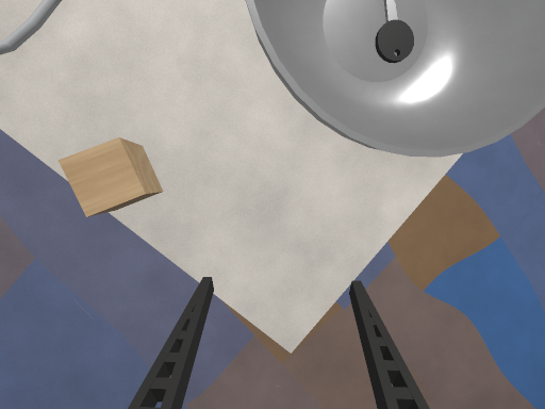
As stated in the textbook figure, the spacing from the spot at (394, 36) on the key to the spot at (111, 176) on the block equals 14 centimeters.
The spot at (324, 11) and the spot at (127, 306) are 16.8 centimeters apart.
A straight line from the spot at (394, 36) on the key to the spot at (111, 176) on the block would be 14 centimeters long.
